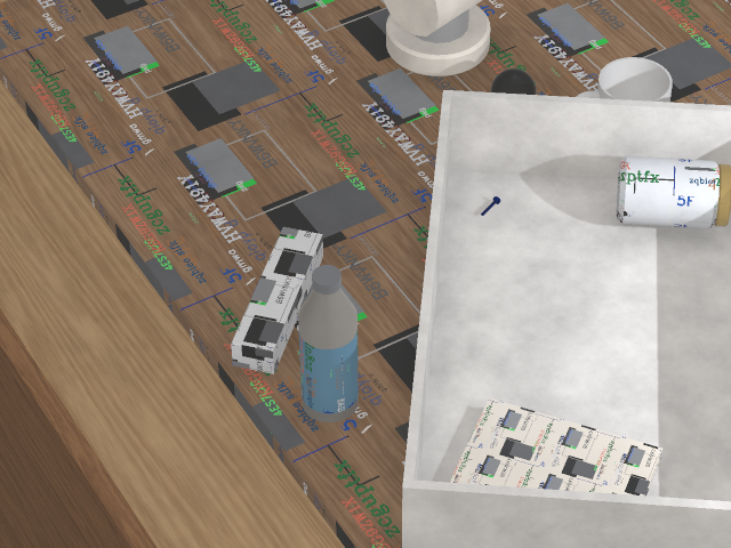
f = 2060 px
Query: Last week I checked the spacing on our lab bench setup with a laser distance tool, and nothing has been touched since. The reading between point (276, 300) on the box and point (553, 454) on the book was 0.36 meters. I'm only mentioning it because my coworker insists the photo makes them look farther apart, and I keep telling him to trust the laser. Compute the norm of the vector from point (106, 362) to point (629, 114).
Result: 1.36 meters
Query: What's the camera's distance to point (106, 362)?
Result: The camera is 3.49 meters from point (106, 362).
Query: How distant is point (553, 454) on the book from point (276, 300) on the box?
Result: The stated value is 0.36 meters.
